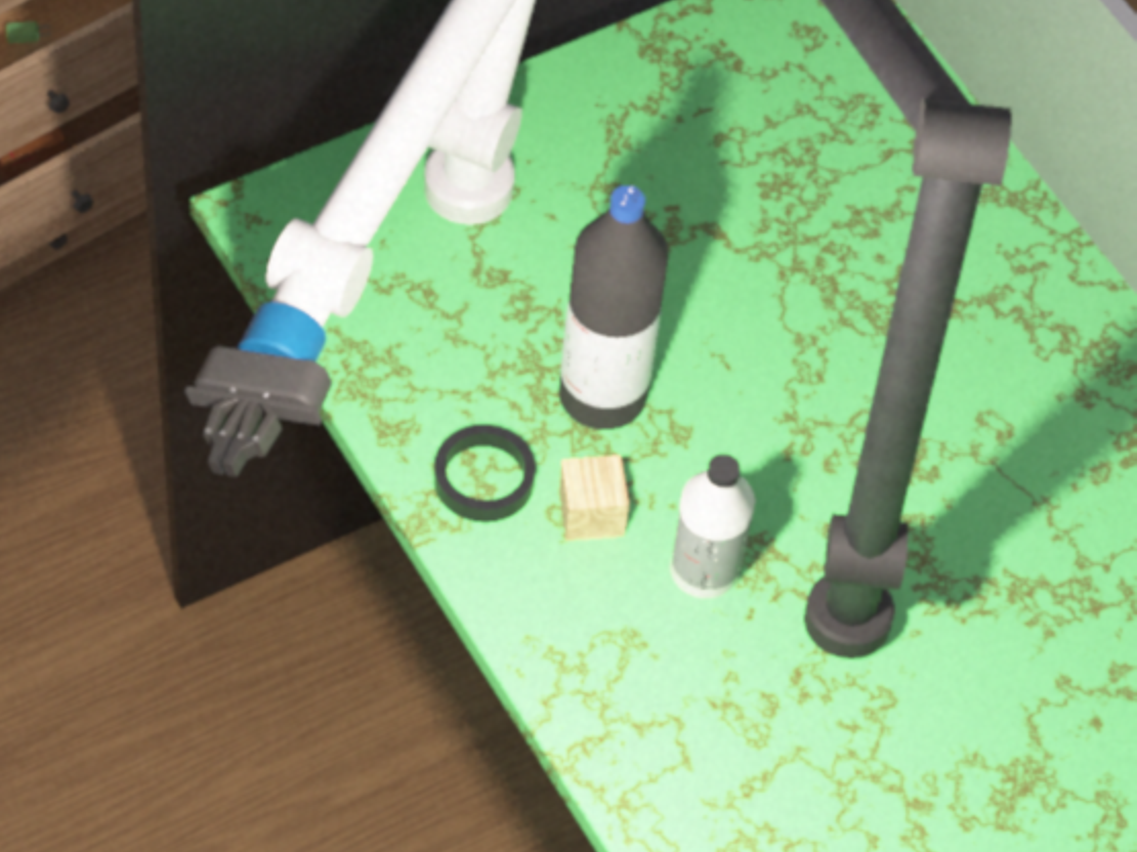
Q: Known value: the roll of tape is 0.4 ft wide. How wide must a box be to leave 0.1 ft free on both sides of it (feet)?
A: 0.6 ft
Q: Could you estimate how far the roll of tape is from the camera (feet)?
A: about 13.2 ft
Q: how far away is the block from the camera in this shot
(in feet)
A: about 12.9 ft
